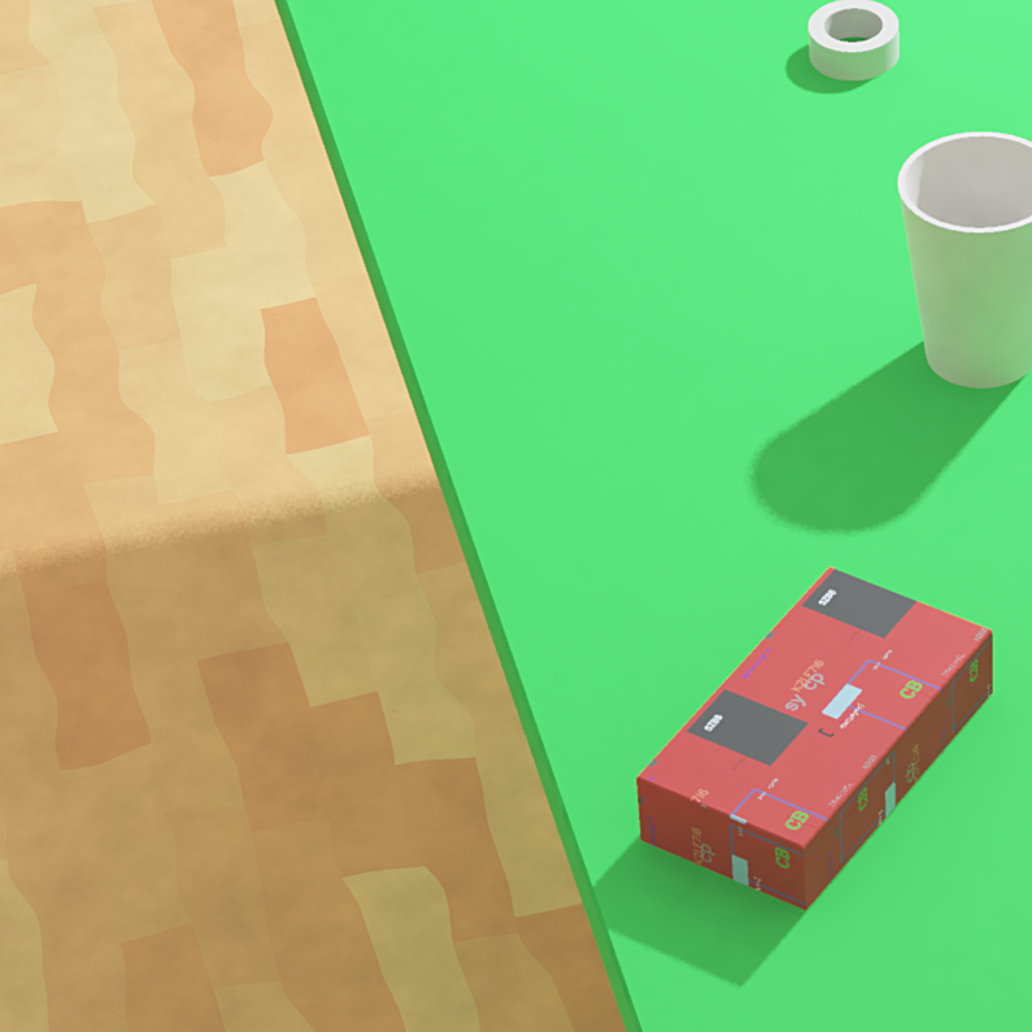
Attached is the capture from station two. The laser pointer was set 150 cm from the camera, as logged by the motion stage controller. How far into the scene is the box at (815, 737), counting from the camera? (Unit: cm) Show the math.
Actual size ≈ 9.6 cm
Edges: (737, 667), (896, 803)
Size in the image = √((896 − 737)² + (803 − 667)²) = 209 px
Focal length ≈ 4920 px
Depth = focal length × actual size ÷ size in the image = 4920 × 9.6 ÷ 209 = 226.0 cm
